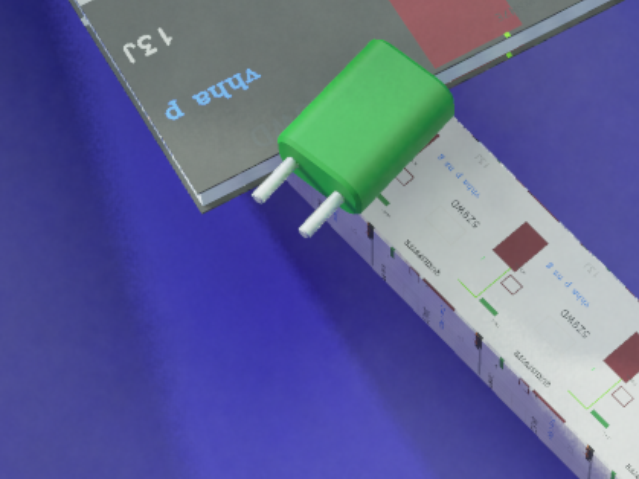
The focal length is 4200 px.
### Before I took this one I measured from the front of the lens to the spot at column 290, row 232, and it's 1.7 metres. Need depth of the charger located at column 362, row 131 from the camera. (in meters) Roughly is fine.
1.5

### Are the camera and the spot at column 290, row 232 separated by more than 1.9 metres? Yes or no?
No

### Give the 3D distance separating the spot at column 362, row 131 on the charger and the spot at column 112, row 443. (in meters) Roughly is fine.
0.2

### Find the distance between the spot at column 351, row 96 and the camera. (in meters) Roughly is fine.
1.6

